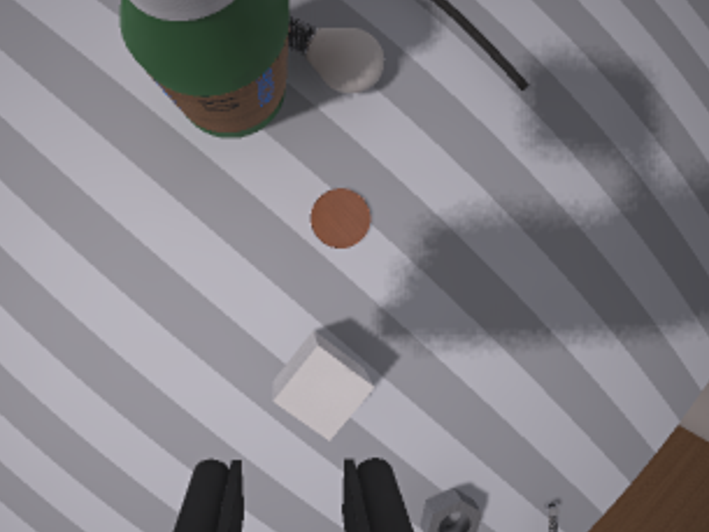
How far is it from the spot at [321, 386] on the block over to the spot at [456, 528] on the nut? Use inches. ~4.4 inches
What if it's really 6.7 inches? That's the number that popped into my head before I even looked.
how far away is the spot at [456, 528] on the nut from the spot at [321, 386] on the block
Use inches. ~4.4 inches
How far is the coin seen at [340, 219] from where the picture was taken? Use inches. ~8.5 inches
